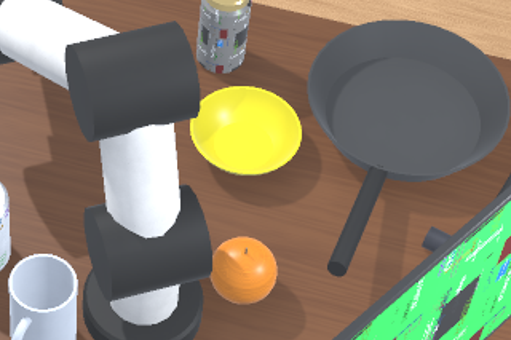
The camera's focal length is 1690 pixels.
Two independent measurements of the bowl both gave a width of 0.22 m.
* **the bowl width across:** 0.22 m
